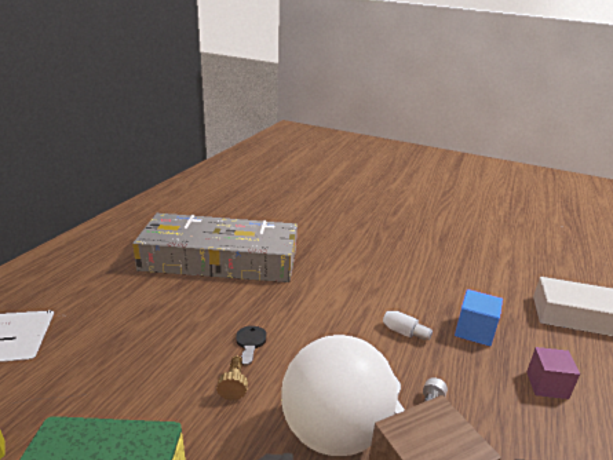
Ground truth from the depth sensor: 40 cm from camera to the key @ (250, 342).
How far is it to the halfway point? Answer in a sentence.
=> That would be 20 cm.
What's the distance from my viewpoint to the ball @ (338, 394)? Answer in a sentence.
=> That's 27.4 cm.
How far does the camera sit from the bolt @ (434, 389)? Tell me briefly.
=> Depth: 34.7 cm.
